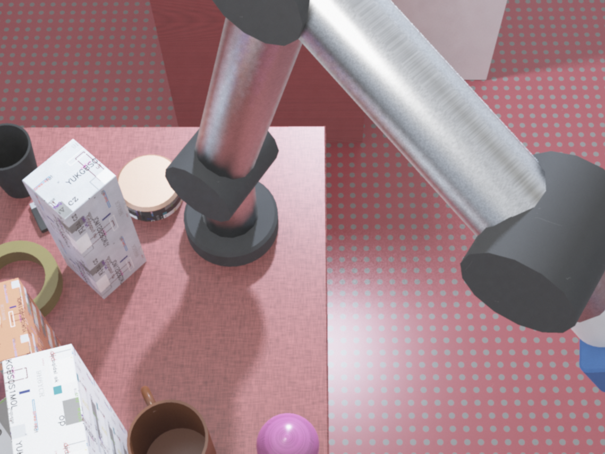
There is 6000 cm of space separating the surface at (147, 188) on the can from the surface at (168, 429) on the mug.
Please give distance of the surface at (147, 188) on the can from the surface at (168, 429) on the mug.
About 30.8 cm, going by the photo. Is 6000 cm a typo?
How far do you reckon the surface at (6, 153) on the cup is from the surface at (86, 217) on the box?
27.4 cm.
